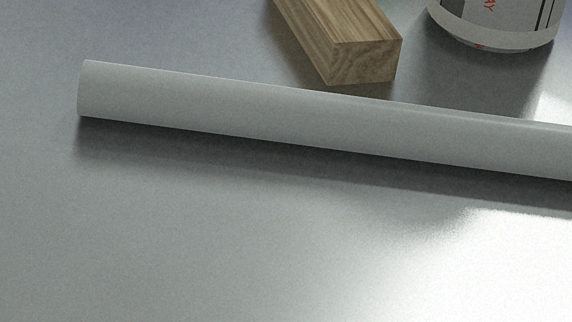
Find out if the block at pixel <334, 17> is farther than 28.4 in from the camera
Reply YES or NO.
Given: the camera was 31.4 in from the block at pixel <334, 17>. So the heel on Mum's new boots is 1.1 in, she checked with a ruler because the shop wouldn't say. YES
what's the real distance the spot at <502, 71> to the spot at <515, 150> 4.7 in
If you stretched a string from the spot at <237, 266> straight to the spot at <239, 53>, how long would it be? 7.7 in
